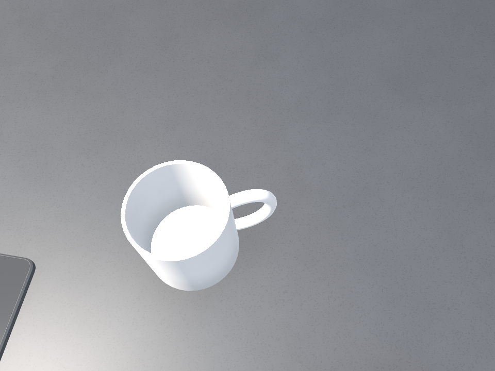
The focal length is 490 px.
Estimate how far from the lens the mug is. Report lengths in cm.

about 43.6 centimeters

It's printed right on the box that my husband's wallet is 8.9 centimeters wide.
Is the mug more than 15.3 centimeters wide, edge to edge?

no

